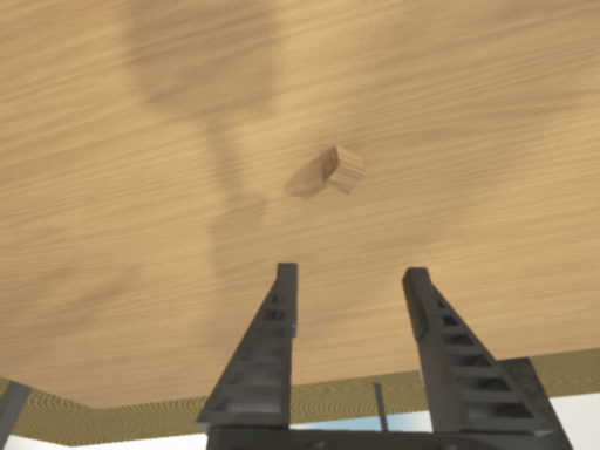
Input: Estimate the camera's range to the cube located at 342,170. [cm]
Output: 22.5
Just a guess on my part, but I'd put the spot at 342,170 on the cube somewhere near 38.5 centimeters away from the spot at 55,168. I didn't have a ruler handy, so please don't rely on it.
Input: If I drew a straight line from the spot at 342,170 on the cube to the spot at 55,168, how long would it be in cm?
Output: 20.5
